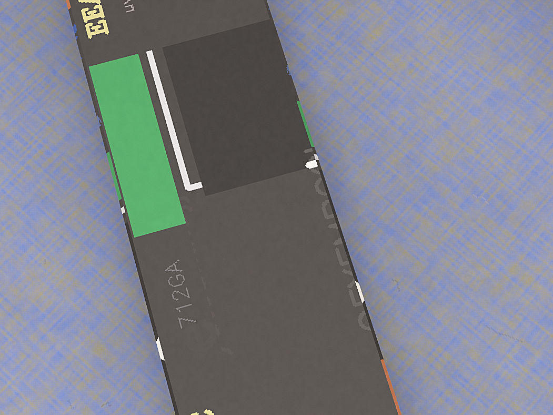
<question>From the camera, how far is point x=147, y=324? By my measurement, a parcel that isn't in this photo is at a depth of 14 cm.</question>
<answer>31.4 cm.</answer>
